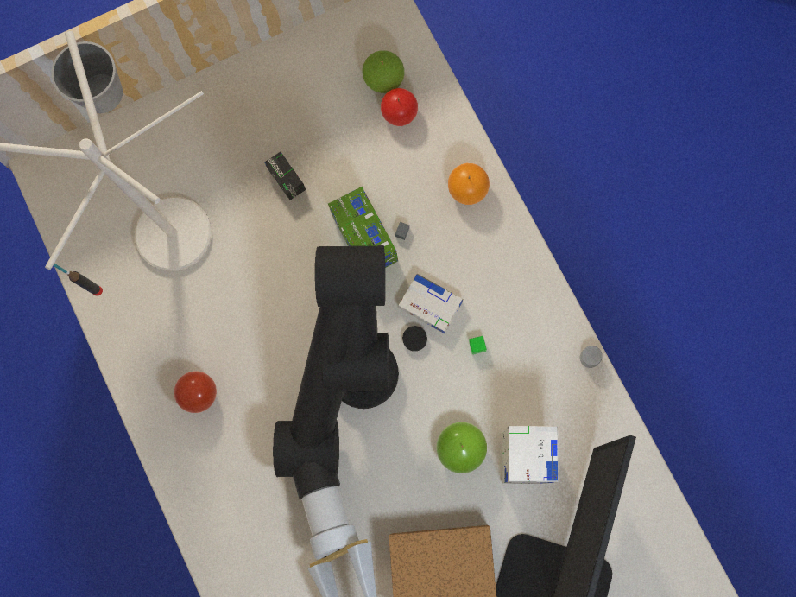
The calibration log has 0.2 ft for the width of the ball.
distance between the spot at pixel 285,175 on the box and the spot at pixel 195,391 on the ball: 1.2 ft
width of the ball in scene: 0.2 ft
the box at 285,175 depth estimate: 5.6 ft
